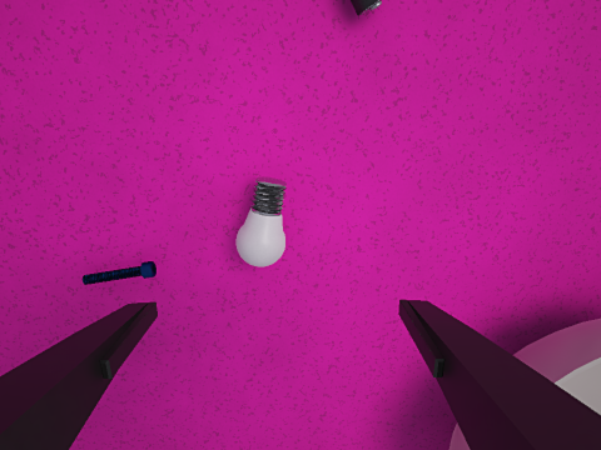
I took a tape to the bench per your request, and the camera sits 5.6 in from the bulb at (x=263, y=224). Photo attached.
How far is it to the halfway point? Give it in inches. 2.8 in
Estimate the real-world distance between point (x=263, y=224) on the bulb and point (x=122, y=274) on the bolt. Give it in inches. Approximately 2.9 in
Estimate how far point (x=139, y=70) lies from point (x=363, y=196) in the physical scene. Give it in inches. Approximately 4.4 in
